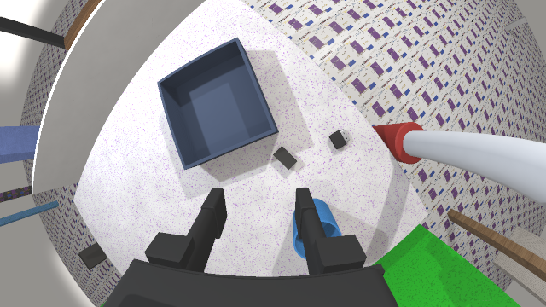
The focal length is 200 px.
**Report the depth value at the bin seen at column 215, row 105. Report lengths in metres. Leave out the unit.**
0.388

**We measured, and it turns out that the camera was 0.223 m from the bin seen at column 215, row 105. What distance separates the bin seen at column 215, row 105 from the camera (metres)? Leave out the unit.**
0.223

